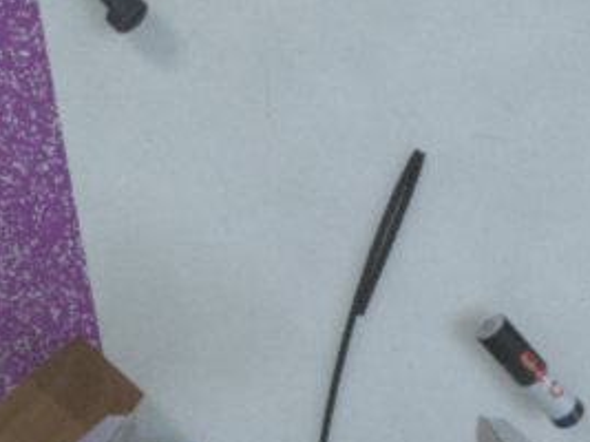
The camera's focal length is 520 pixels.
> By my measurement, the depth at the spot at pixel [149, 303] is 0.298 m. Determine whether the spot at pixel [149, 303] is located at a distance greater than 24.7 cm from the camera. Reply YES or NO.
YES
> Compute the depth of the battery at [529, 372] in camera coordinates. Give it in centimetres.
~27.6 cm
